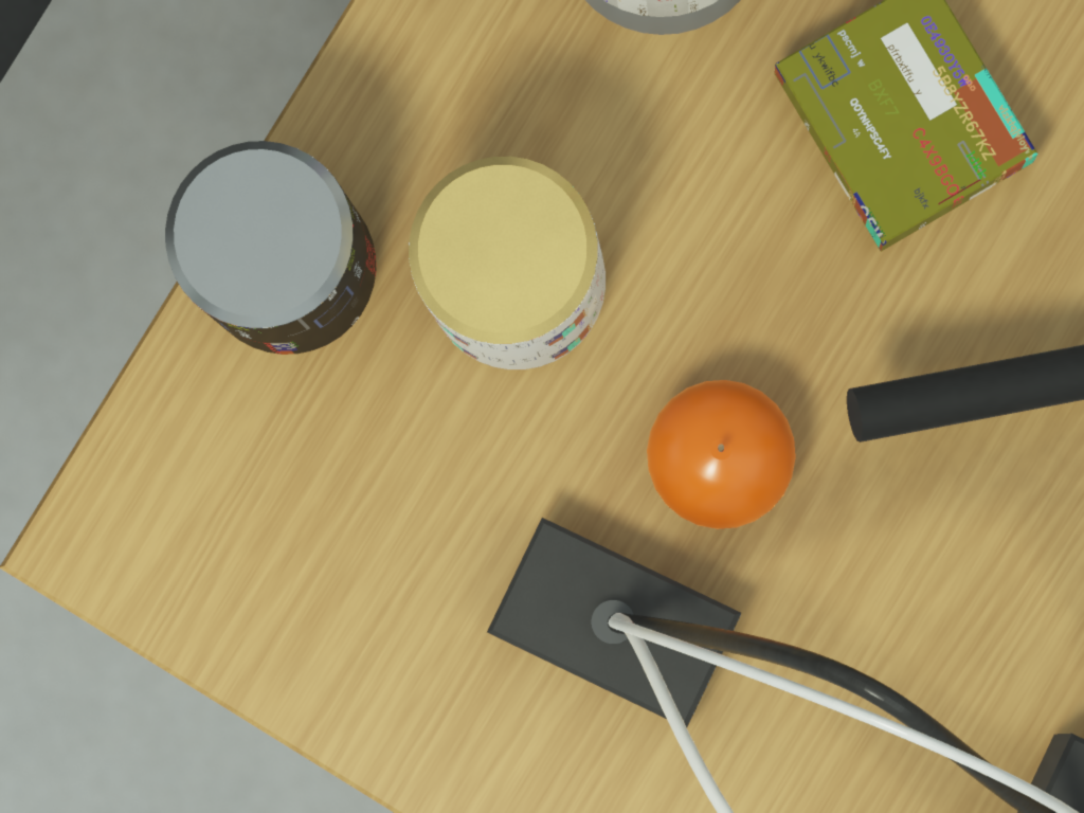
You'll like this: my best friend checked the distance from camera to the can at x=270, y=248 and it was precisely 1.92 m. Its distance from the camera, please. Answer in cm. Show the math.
Distance from the camera ≈ 192.0 cm (given)
No estimate is needed, so the answer is 192.0 cm.
